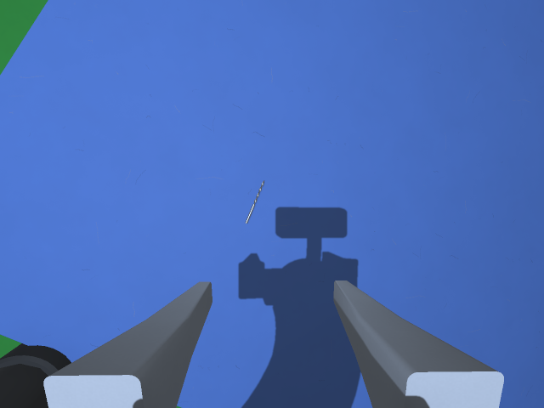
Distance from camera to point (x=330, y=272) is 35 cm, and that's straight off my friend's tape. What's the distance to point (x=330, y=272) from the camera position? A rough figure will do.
35 cm
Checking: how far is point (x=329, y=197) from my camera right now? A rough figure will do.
About 34 cm
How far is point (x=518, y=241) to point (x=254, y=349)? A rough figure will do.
About 47 cm
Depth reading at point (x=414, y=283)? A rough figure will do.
About 37 cm
